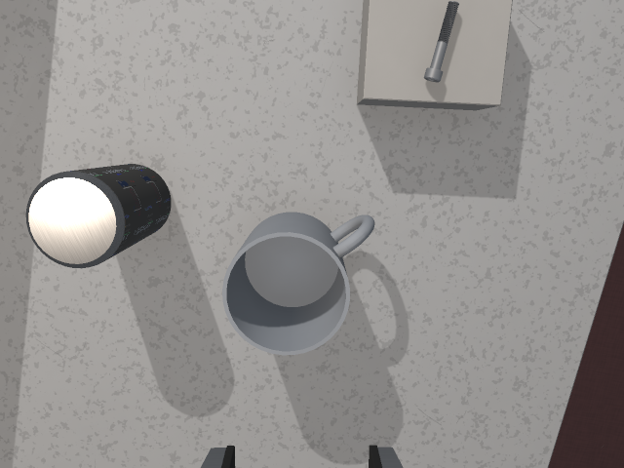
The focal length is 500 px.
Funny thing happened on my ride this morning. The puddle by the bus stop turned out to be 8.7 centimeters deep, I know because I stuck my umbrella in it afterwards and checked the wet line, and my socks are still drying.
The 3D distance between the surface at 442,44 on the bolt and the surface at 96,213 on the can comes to 26.8 centimeters.
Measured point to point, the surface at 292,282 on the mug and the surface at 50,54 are 28.8 centimeters apart.
